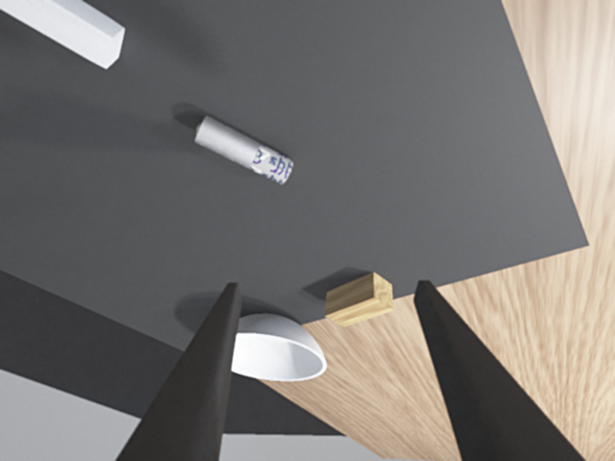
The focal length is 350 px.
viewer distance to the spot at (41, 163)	21.5 cm
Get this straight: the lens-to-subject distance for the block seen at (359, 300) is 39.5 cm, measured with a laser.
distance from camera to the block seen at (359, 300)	39.5 cm
